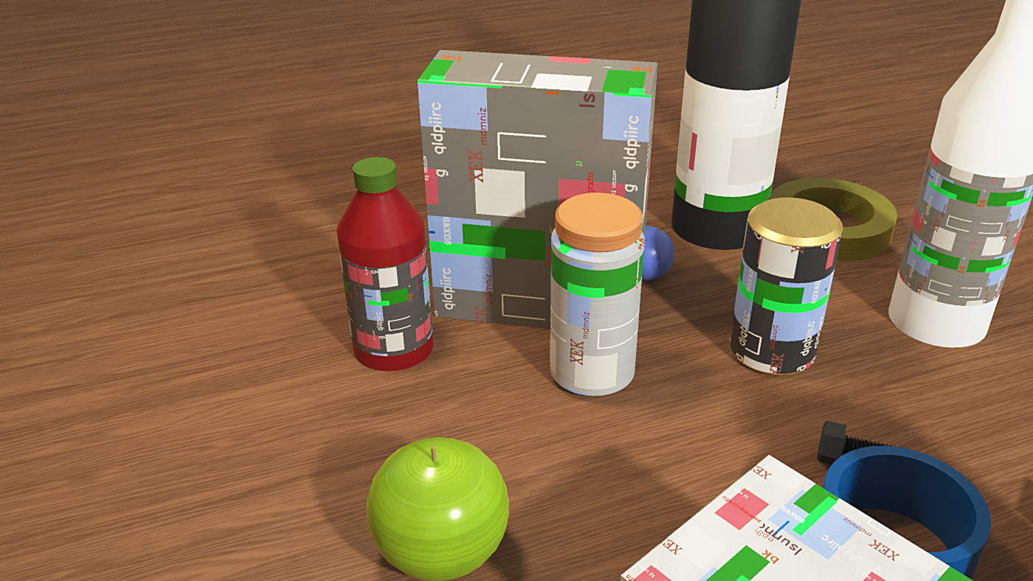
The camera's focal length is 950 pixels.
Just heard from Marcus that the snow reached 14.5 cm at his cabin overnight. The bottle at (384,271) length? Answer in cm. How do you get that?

Distance ≈ 69.8 cm
Endpoints: (373, 157), (394, 370)
Size in the image = √((394 - 373)² + (370 - 157)²) = 214 px
Actual size = distance · size in the image / focal length = 69.8 · 214 / 950 = 15.7 cm
